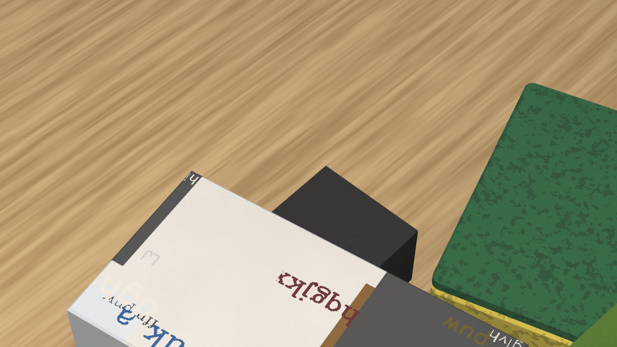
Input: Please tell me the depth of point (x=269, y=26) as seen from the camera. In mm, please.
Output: Relative to the camera, point (x=269, y=26) sits at a depth of 568 mm.
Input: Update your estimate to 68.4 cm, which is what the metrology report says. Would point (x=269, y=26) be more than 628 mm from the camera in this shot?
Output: Yes
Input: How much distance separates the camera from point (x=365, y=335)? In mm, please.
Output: Relative to the camera, point (x=365, y=335) sits at a depth of 457 mm.
